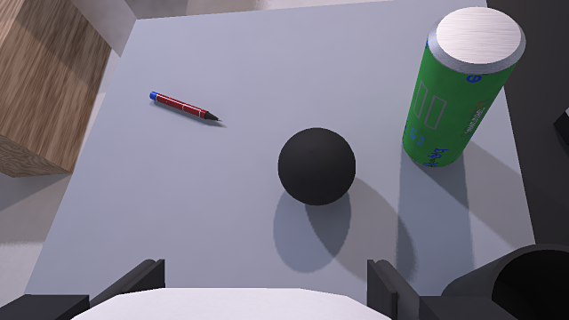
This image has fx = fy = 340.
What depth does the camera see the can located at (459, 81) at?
201 millimetres

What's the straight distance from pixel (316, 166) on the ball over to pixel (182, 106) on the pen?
197 millimetres

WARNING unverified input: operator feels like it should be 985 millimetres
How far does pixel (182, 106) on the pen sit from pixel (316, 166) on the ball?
197 millimetres

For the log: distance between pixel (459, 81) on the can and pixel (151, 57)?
375 millimetres

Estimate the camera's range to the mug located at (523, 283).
232 millimetres

